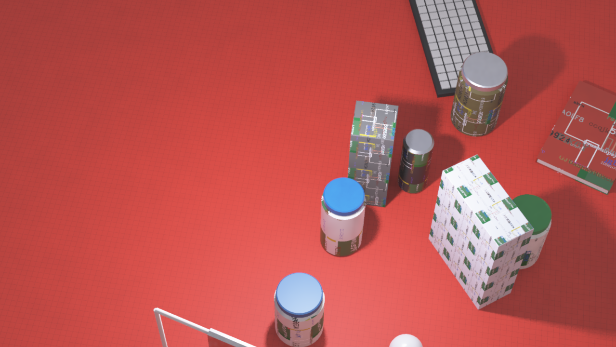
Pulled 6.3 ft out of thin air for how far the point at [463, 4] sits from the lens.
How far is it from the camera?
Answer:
7.2 ft
